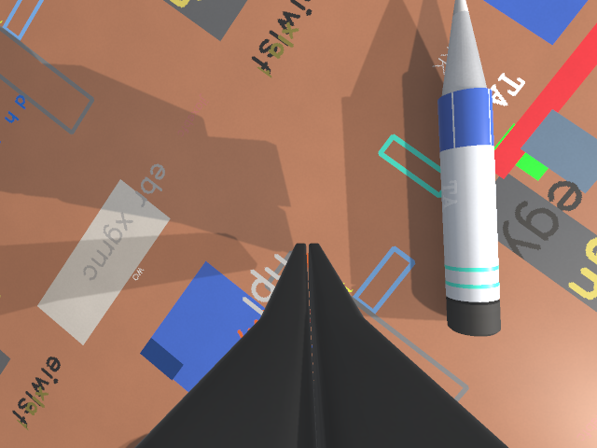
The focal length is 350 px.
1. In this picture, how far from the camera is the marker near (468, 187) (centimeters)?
10.7 cm.
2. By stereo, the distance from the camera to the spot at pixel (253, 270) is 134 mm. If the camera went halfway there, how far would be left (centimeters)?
6.7 cm.
